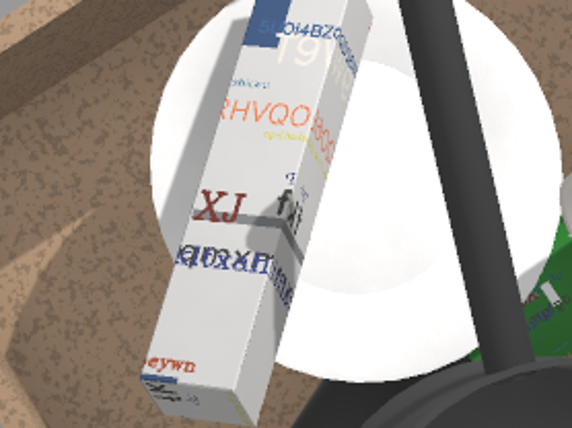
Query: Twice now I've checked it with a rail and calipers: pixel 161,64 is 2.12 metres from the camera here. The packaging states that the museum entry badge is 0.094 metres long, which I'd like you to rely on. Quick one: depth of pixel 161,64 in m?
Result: 2.12 metres
